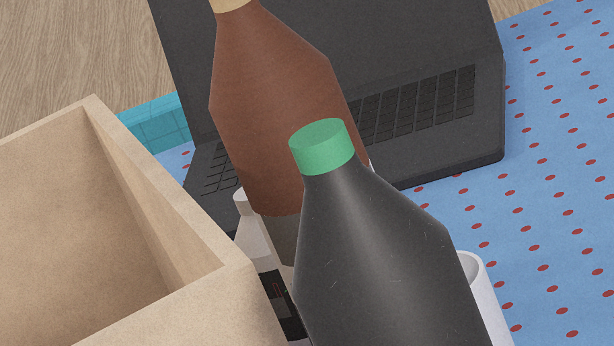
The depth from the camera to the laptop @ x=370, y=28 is 1762 millimeters.
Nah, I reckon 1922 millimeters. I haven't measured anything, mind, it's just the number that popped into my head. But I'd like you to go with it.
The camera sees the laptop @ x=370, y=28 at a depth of 1762 millimeters.
